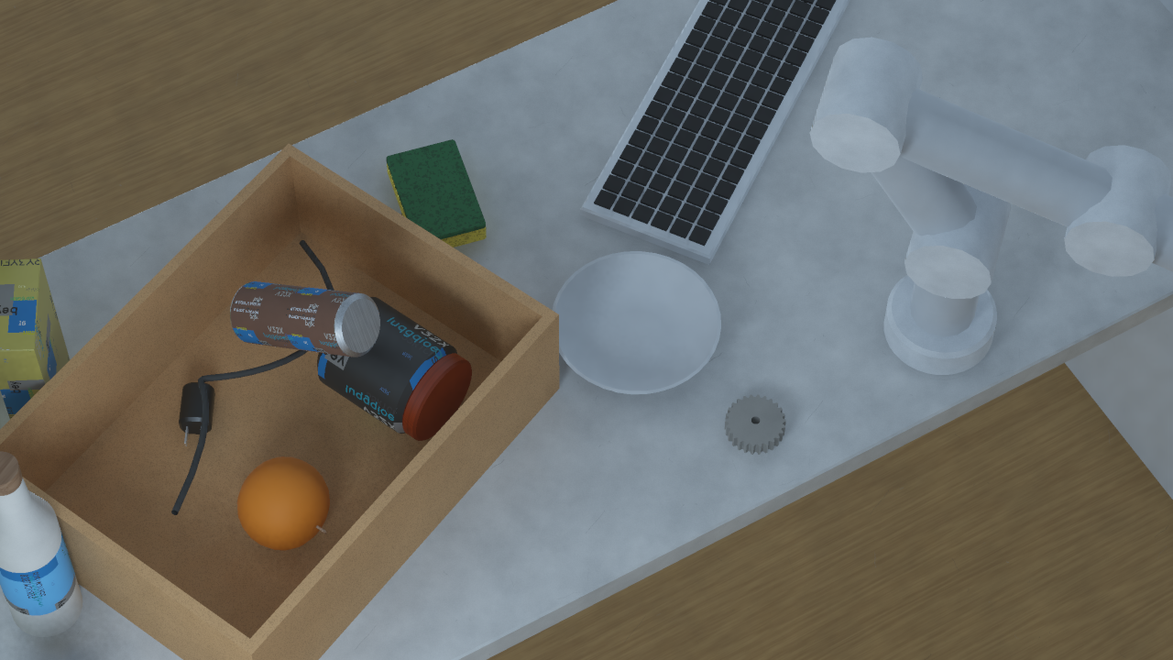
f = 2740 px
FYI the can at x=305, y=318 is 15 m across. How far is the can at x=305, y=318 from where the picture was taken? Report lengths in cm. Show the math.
15 m can't be right, so I'll go by the picture.
Actual size ≈ 5.1 cm
Edges: (301, 349), (308, 288)
Size in pixels = √((308 − 301)² + (349 − 288)²) = 61 px
Distance from the camera = focal length × actual size ÷ size in pixels = 2740 × 5.1 ÷ 61 = 229.1 cm
